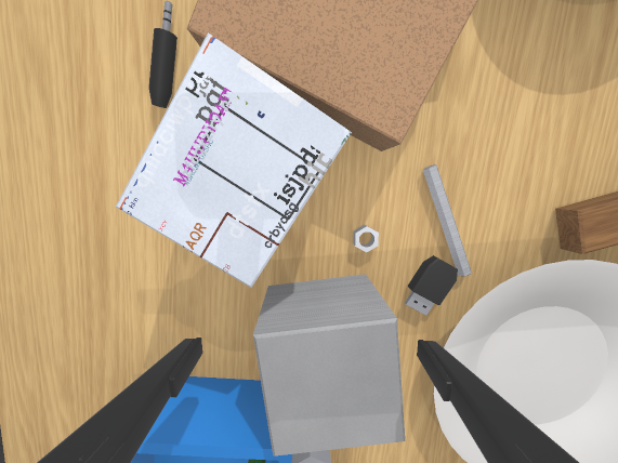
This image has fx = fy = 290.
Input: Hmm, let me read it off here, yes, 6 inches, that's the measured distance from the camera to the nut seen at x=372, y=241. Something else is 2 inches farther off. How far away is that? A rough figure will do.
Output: Going by the figure you gave, it's 8 inches.
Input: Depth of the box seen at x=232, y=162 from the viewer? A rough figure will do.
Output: 4 inches.
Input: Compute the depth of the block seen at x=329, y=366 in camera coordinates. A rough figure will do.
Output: 4 inches from the camera.
